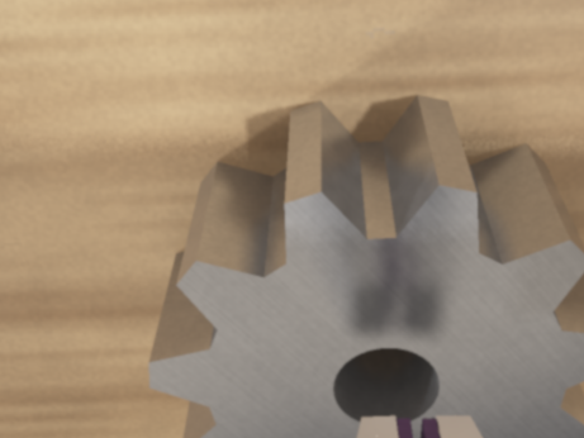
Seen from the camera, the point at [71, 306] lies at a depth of 12 cm.
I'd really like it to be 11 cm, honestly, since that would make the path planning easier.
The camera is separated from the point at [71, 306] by 12 cm.
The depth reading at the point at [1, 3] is 9 cm.
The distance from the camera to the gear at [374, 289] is 9 cm.
